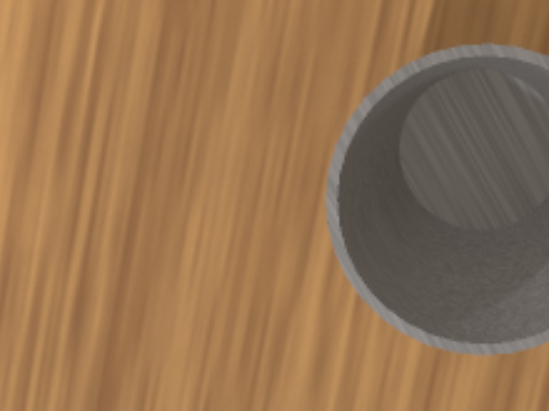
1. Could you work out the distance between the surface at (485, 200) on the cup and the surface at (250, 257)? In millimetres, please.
roughly 78 mm
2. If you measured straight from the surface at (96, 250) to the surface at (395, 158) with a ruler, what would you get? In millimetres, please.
Approximately 102 mm.
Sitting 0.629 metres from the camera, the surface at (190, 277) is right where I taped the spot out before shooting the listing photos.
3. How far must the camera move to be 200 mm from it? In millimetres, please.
That comes to 429 mm.
